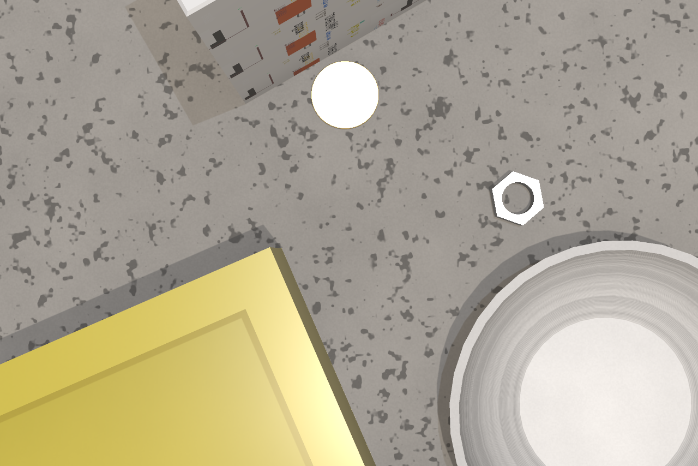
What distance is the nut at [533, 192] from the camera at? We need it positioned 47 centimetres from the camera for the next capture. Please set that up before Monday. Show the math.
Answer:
Actual size: about 1.7 cm
Endpoints: (492, 203), (541, 194)
Apparent size = sqrt((541 - 492)^2 + (203 - 194)^2) = 50 px
Focal length: about 1440 px
Depth = focal length * actual size / apparent size = 1440 * 1.7 / 50 = 49.0 cm
